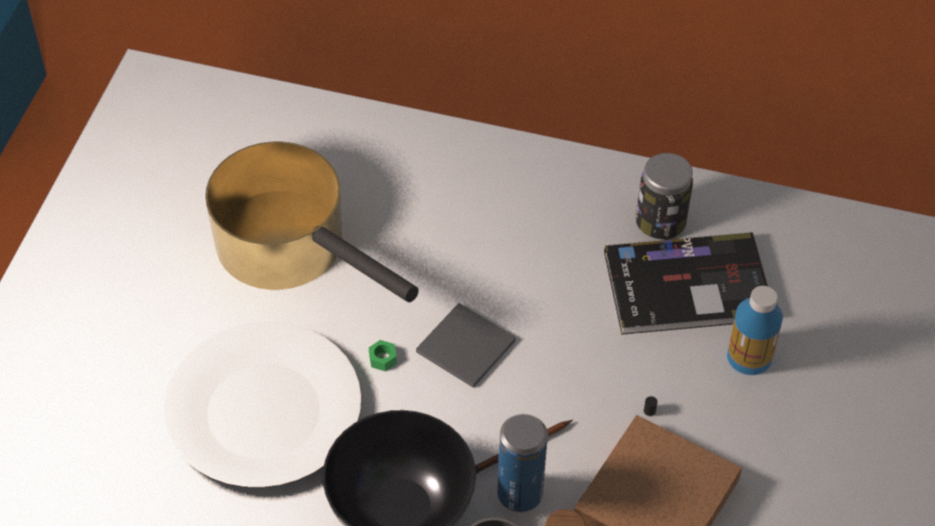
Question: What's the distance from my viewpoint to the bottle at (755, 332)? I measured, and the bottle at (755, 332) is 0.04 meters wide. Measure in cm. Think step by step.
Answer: Real size ~ 4.0 cm, as given
Edge pixels: (733, 324), (777, 335)
Size in the image = sqrt((777 - 733)**2 + (335 - 324)**2) = 45 px
Focal length ~ 1760 px
Depth = focal length * real size / size in the image = 1760 * 4.0 / 45 = 156.4 cm
